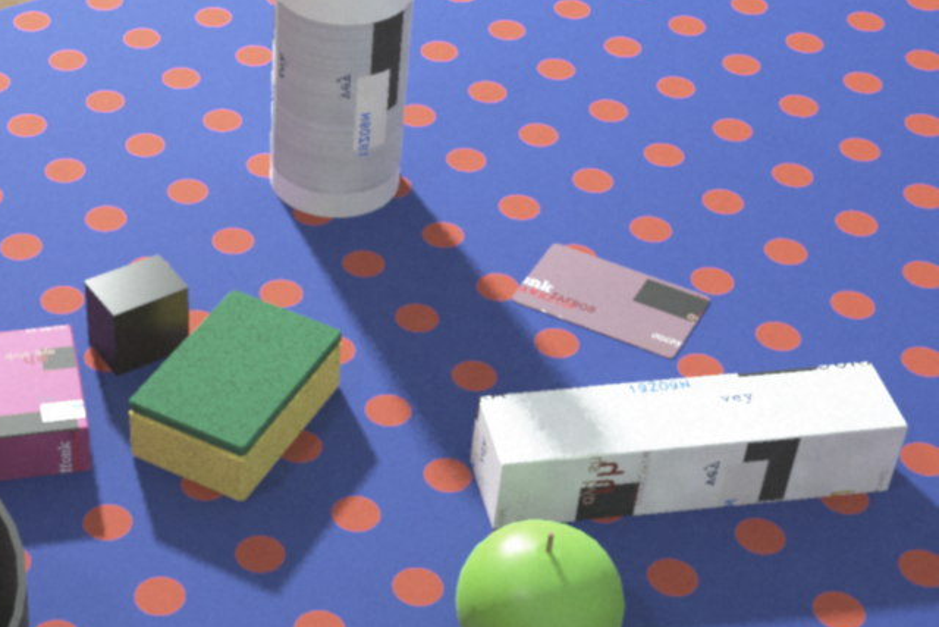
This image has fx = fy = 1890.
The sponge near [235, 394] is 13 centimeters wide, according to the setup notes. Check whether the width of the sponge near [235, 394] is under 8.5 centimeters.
Nope.
